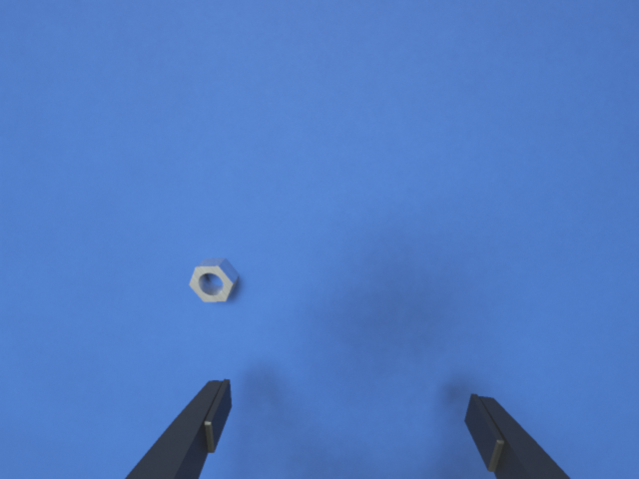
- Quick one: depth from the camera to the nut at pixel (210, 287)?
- 12.6 centimetres
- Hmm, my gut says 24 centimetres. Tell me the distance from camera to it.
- 12.6 centimetres
